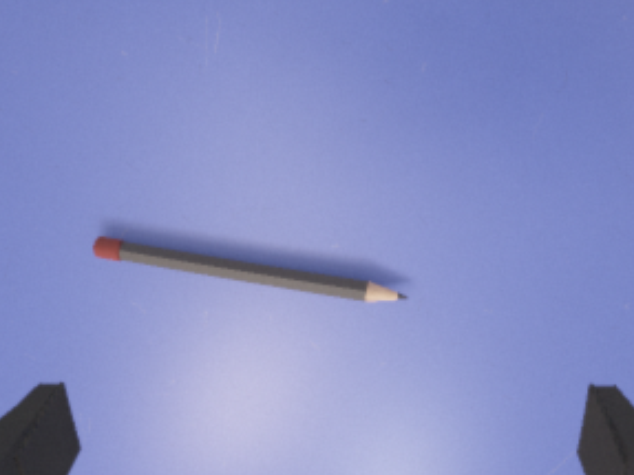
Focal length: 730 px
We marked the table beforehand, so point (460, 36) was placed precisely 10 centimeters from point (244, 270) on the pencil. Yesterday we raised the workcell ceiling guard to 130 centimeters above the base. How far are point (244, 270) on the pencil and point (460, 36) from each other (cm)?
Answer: 10 centimeters
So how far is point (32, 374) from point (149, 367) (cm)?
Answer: 6.1 centimeters
